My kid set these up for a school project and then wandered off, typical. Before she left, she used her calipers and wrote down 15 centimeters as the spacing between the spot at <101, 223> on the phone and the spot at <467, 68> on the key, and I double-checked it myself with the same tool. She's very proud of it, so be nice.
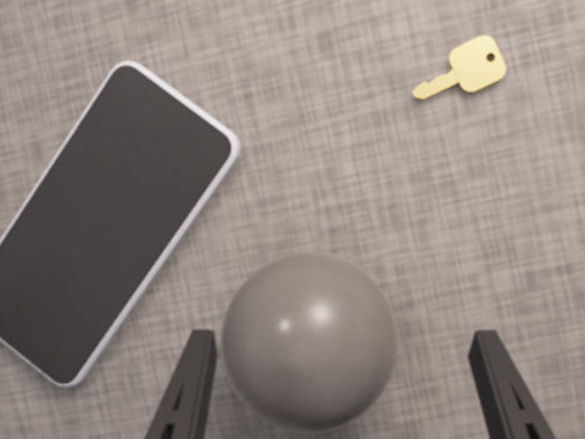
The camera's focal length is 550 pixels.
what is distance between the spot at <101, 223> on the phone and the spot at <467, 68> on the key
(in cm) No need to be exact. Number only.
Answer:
15
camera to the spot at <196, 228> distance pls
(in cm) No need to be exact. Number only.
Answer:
22
